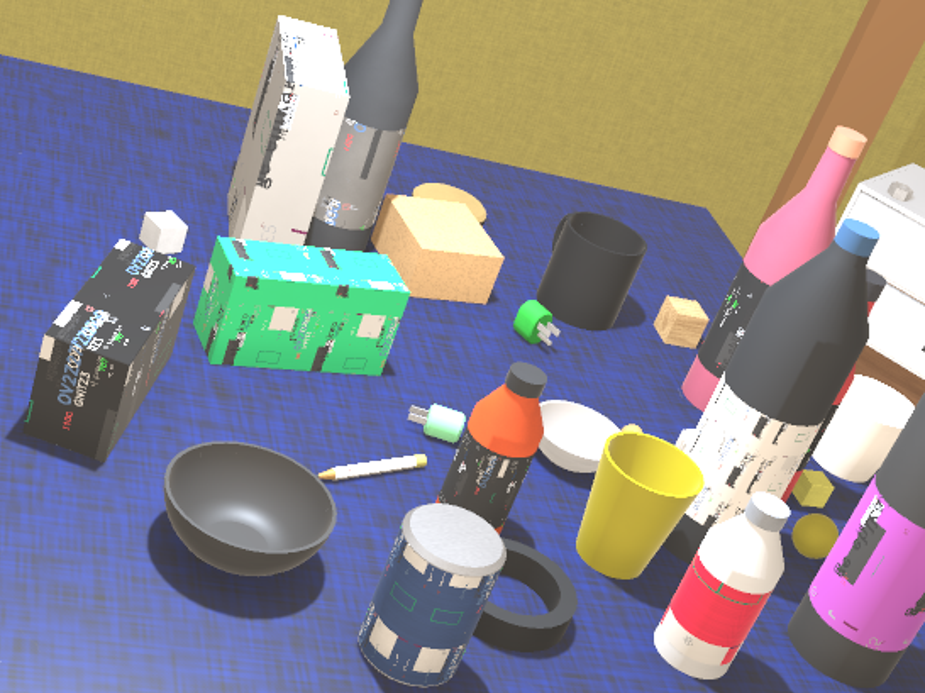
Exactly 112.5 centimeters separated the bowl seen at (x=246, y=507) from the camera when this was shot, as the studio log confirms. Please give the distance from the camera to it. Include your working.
Depth ≈ 112.5 cm (your figure)
There's nothing to calculate: the depth is 112.5 cm.
